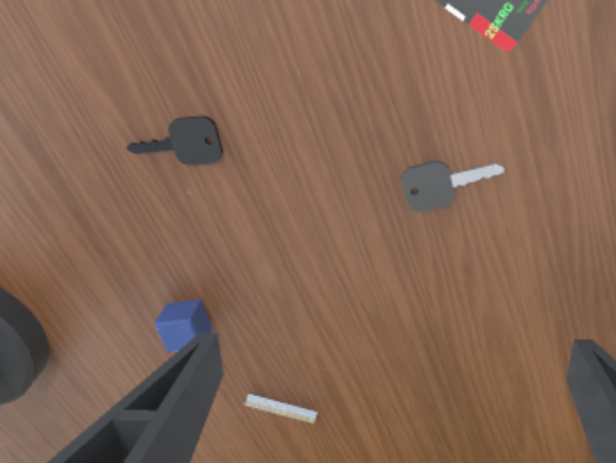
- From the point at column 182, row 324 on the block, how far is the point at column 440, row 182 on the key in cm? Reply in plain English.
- Close to 16 cm.
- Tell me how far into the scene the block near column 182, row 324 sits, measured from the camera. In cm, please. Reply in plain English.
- It's about 31.8 cm away.
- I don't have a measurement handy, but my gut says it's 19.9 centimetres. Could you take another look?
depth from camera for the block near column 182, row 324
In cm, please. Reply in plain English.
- The camera is 31.8 cm from the block near column 182, row 324.
